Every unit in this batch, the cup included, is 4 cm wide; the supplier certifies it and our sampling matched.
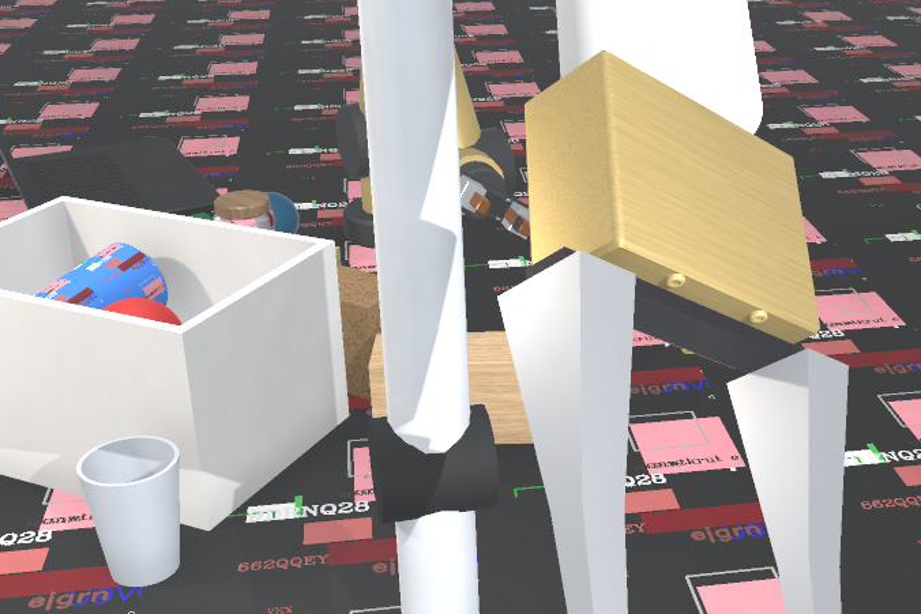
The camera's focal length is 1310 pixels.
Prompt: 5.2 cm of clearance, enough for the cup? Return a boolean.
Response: true

